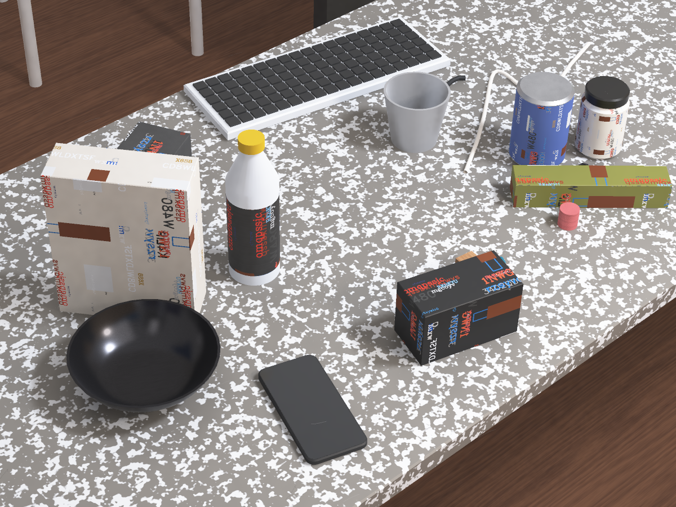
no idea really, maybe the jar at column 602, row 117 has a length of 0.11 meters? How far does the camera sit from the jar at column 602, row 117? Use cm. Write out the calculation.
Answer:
Real size: about 10.8 cm
Edges: (594, 158), (610, 76)
Apparent size = sqrt((610 - 594)^2 + (158 - 76)^2) = 84 px
Focal length: about 1460 px
Depth = focal length * real size / apparent size = 1460 * 10.8 / 84 = 187.7 cm
